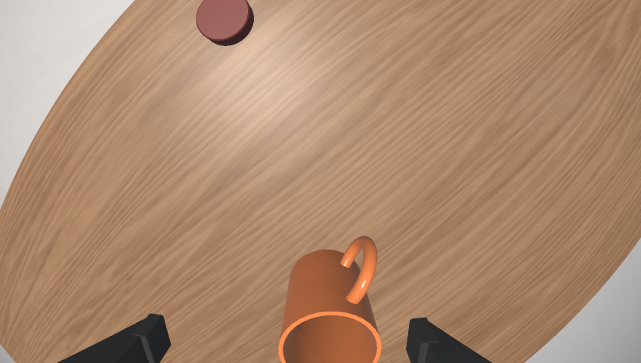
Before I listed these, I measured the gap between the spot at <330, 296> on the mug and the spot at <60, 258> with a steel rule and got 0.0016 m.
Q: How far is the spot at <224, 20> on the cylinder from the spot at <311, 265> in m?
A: Roughly 0.21 m
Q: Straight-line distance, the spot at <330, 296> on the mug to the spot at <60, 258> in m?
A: Roughly 0.33 m. The 0.0016 m figure must have the wrong number or unit.
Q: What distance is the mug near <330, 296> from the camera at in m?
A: Roughly 0.21 m
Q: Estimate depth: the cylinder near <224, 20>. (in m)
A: Roughly 0.23 m
